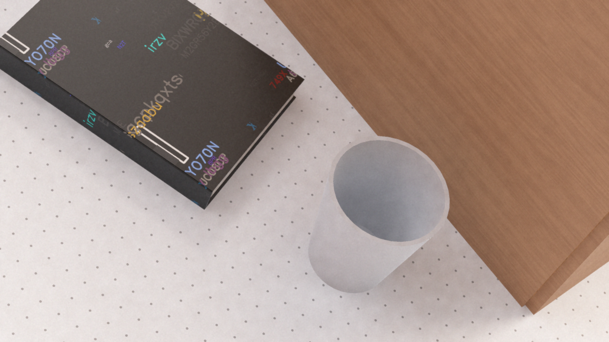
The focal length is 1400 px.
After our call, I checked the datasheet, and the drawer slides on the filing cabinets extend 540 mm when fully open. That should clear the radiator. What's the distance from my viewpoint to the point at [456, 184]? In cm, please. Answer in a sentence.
The distance from the camera to the point at [456, 184] is 95.3 cm.
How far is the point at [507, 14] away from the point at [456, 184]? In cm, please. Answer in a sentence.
In the real scene, the point at [507, 14] and the point at [456, 184] are separated by 15.4 cm, point to point.
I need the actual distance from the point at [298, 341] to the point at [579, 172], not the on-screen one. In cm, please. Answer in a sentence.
The 3D distance between the point at [298, 341] and the point at [579, 172] comes to 20.8 cm.
